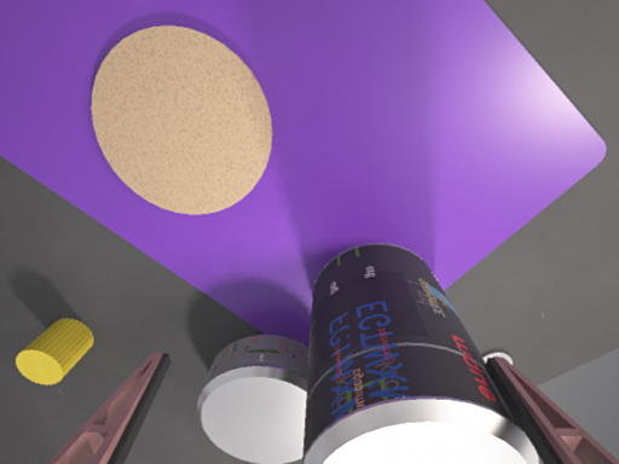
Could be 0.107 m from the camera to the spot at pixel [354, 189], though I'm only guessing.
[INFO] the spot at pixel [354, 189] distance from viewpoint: 0.178 m
